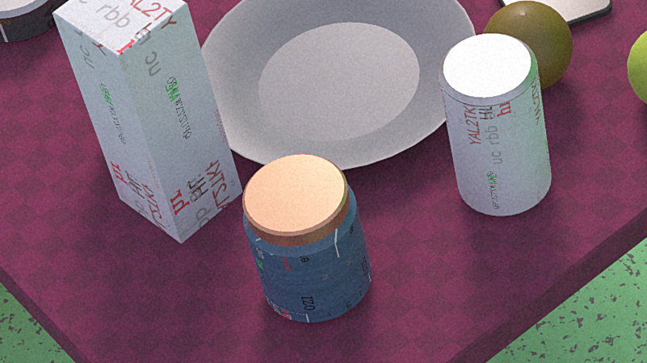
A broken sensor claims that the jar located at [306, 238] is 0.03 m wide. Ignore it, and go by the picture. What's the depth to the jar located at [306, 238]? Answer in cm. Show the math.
Actual size ≈ 7.4 cm
Endpoints: (252, 254), (360, 222)
Size in the image = √((360 - 252)² + (254 - 222)²) = 113 px
Focal length ≈ 2060 px
Distance = focal length × actual size / size in the image = 2060 × 7.4 / 113 = 134.9 cm
